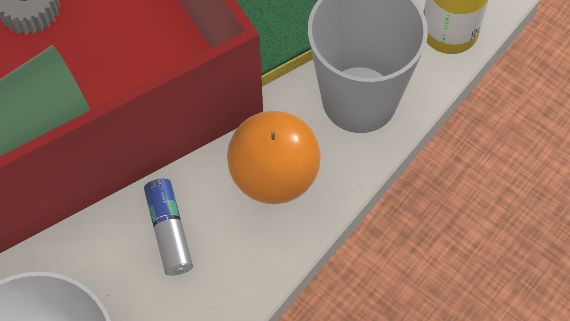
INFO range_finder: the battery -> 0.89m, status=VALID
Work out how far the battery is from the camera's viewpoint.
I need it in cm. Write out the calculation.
Distance ~ 89.0 cm (your figure)
Answer: 89.0 cm
